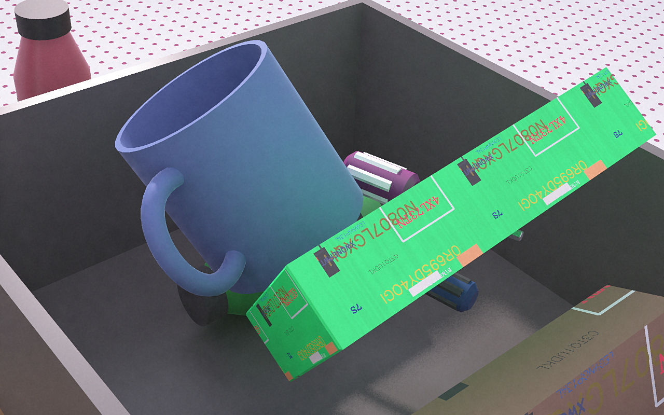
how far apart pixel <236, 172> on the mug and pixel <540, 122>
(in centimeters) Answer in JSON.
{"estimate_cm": 13}
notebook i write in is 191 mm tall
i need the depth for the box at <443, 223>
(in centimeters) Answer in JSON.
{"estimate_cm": 33.8}
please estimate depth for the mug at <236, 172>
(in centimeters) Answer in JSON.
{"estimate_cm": 38.8}
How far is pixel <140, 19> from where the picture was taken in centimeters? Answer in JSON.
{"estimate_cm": 271.8}
